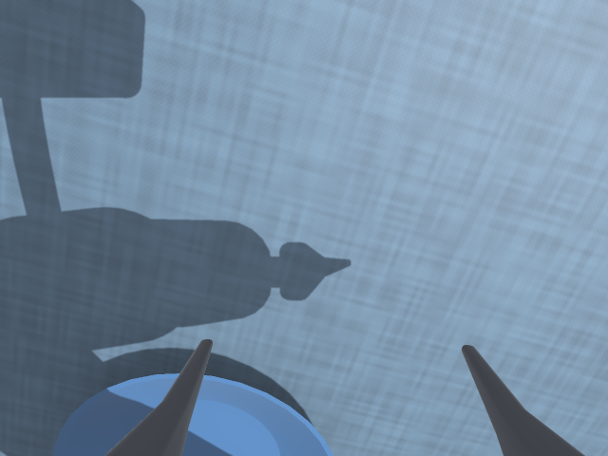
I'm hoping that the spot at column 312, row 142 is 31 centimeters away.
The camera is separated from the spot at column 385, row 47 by 19.7 centimeters.
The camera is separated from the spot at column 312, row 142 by 21.3 centimeters.
